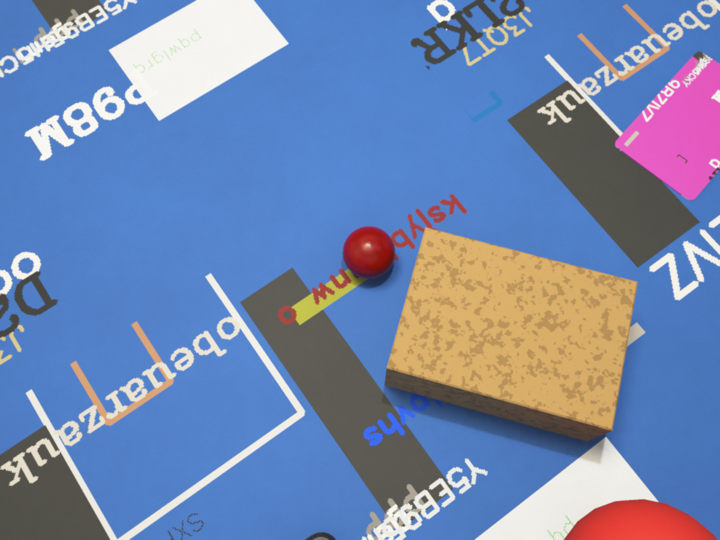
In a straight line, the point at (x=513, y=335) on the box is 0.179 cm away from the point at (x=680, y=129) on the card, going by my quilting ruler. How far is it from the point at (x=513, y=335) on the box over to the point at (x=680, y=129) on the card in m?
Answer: That 0.179 cm doesn't fit this picture. I'd estimate 0.179 metres.
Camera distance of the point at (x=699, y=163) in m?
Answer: about 0.426 metres
